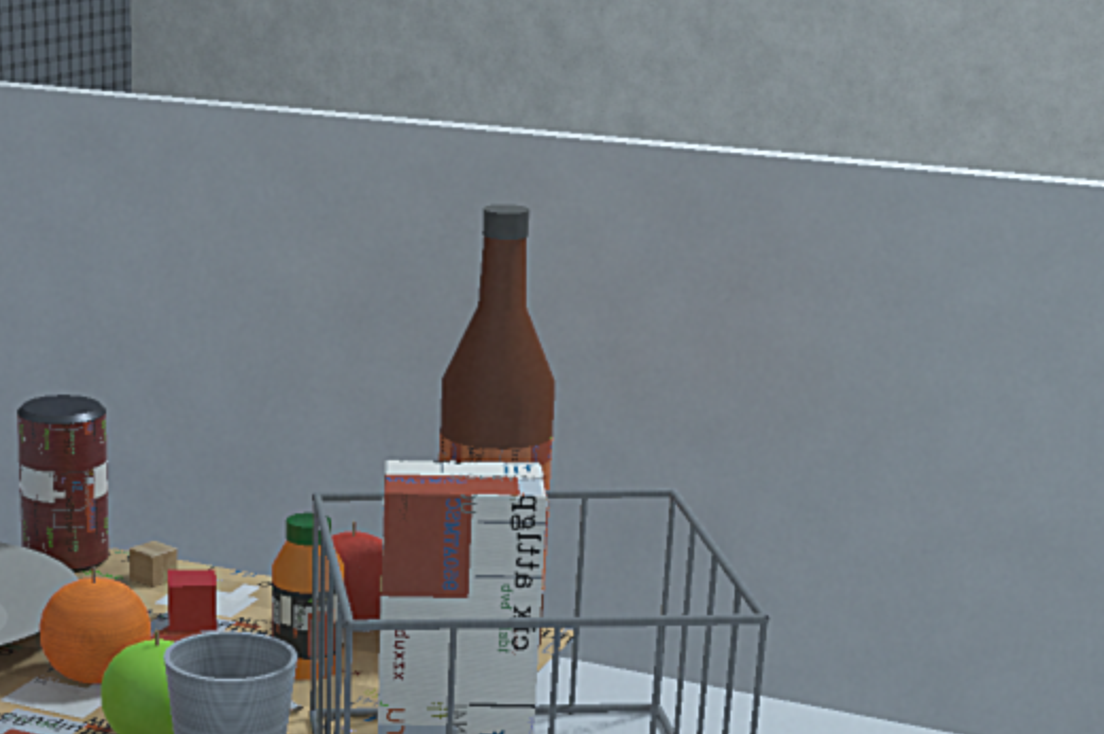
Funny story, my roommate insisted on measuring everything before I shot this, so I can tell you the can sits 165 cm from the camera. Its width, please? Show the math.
Depth ≈ 165.0 cm, as given
Opposite edges: (20, 483), (107, 483)
Size in the image = 107 − 20 = 87 px
Focal length ≈ 2310 px
Real size = depth × size in the image / focal length = 165.0 × 87 / 2310 = 6.2 cm
